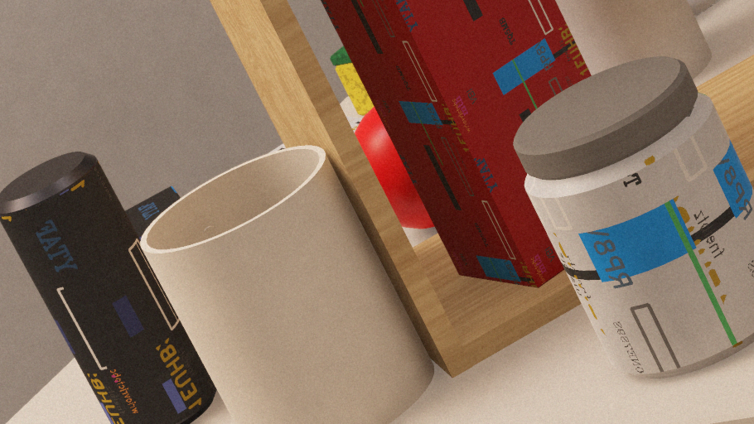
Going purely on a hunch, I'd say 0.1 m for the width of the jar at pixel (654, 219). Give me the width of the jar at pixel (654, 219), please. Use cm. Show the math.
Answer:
Distance ≈ 127.7 cm
Endpoints: (562, 263), (745, 174)
Span in pixels = √((745 - 562)² + (263 - 174)²) = 203 px
Focal length ≈ 3170 px
True span = distance × span in pixels / focal length = 127.7 × 203 / 3170 = 8.2 cm
